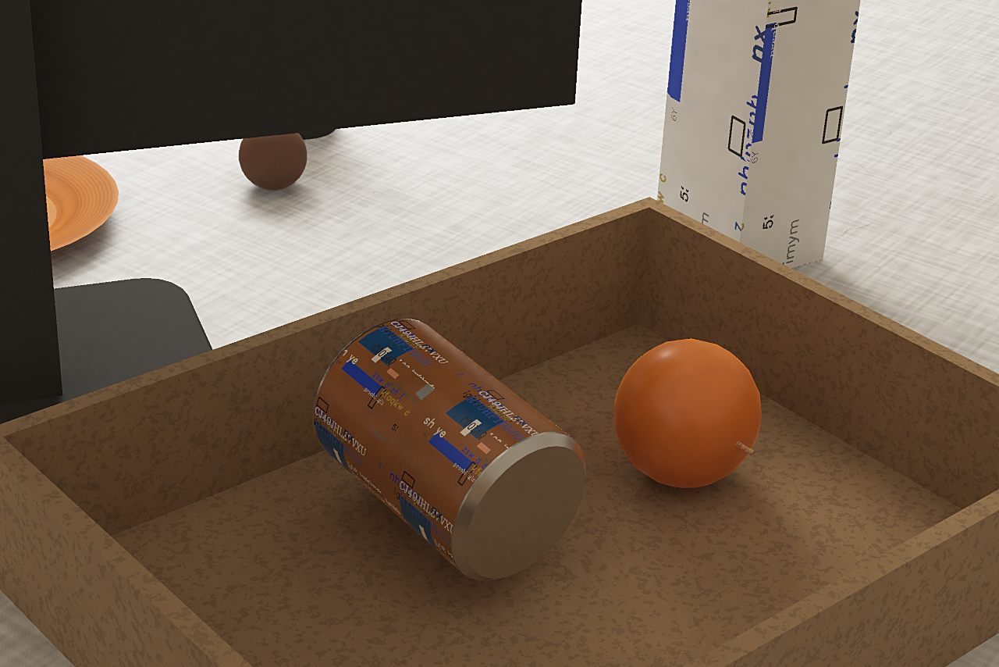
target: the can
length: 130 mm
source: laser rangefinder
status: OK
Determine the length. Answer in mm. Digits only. 130
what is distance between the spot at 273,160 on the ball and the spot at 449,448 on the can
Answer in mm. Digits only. 431
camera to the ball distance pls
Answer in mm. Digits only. 1186
